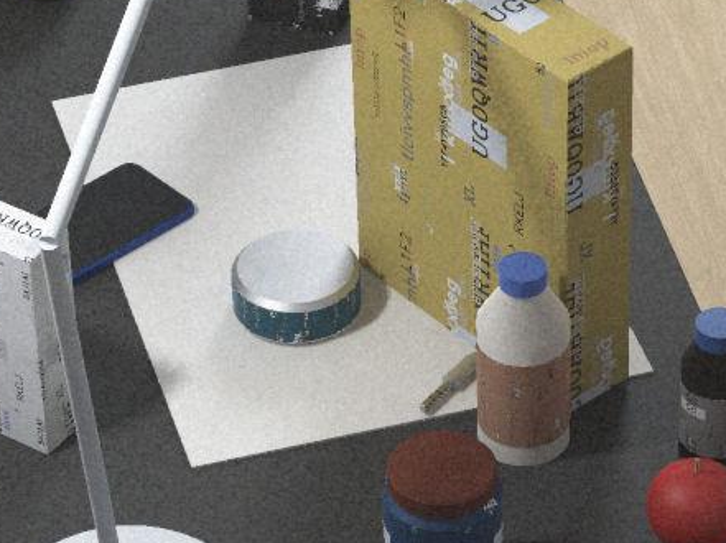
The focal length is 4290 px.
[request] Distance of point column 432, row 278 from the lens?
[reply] Roughly 280 cm.
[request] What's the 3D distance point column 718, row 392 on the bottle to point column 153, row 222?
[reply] My estimate is 45 cm.
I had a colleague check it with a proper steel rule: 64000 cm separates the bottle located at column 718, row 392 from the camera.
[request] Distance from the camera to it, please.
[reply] I think there's been a mix-up: it looks like 266 cm, not 64000 cm.
